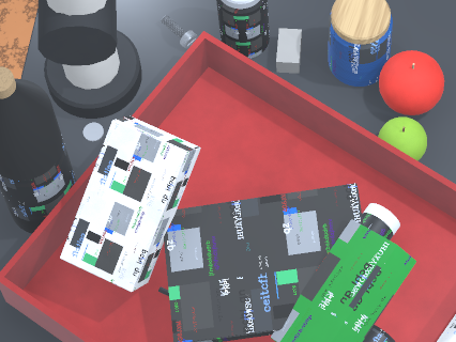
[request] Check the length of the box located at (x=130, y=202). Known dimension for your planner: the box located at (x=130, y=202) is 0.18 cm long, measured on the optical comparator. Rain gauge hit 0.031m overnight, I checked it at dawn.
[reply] 0.18 cm can't be right. It looks like about 0.18m.
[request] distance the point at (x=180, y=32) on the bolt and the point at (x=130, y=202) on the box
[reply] 0.31m
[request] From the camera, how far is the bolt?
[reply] 2m
